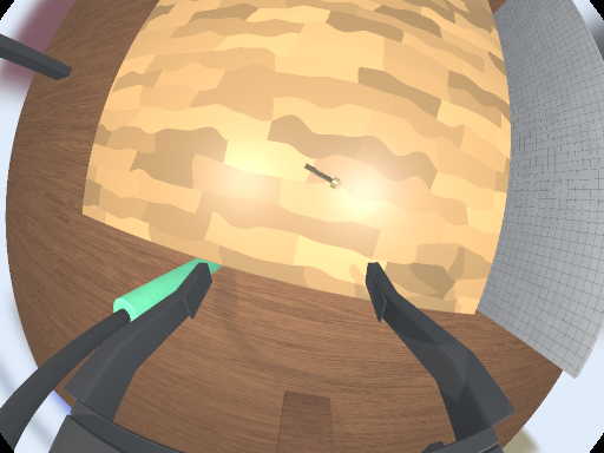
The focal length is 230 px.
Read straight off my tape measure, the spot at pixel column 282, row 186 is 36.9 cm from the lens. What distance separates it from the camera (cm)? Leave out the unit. 36.9
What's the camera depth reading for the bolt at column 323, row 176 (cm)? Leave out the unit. 35.3
